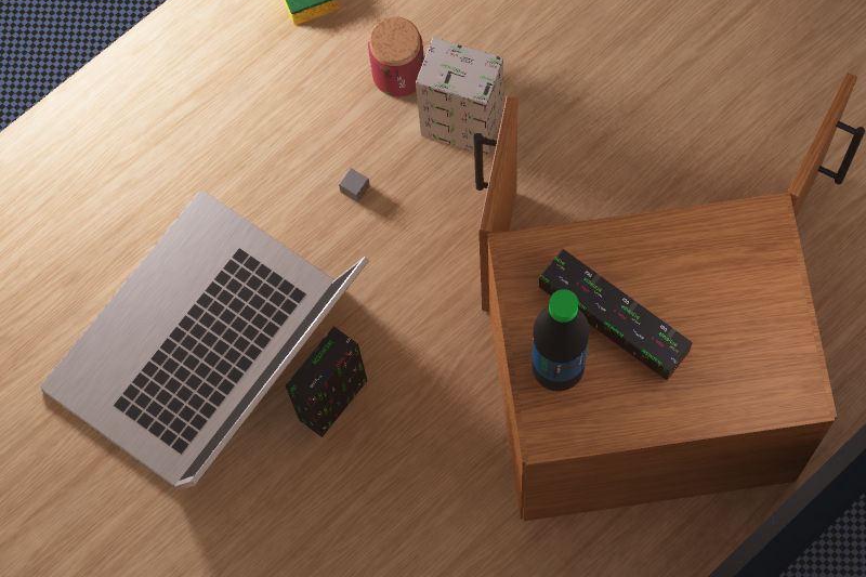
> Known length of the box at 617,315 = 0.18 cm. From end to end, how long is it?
About 0.18 m, going by the photo. Is 0.18 cm a typo?
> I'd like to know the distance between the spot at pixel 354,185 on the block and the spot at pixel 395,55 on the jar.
0.18 m
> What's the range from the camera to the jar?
Roughly 2.54 m from the viewpoint.
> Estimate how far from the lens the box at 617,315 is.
2.17 m, roughly.
